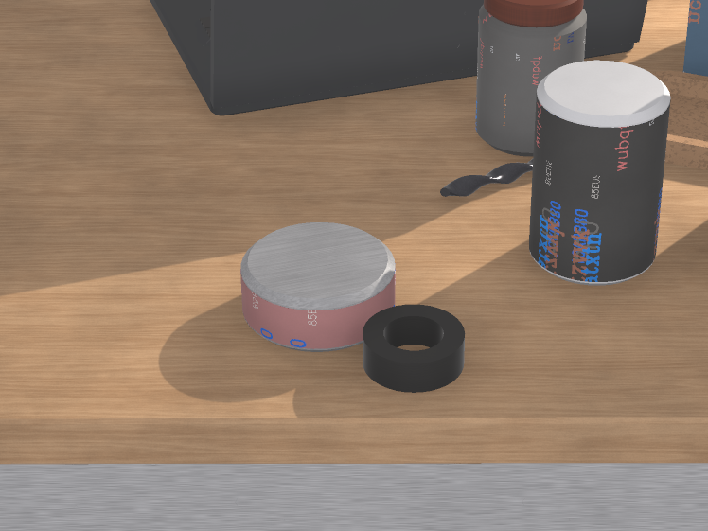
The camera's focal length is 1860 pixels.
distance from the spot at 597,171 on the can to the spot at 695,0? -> 0.257 meters
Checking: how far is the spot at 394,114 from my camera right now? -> 1.235 meters
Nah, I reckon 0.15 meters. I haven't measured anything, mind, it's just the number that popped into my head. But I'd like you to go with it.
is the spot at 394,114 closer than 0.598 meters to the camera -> no
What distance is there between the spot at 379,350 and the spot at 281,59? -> 0.302 meters
